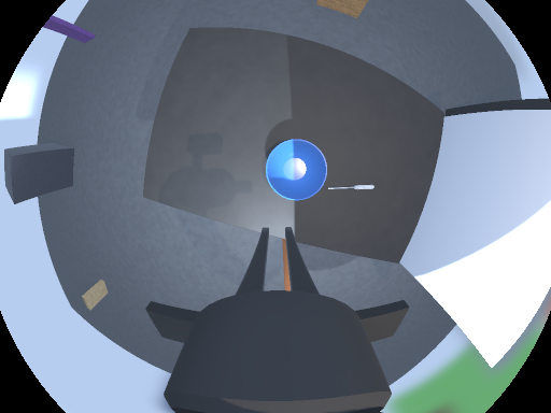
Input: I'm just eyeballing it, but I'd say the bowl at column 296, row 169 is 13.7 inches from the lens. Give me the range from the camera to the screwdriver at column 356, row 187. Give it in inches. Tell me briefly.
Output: Roughly 18.2 inches from the viewpoint.
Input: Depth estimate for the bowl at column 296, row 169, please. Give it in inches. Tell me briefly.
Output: Close to 18.1 inches.
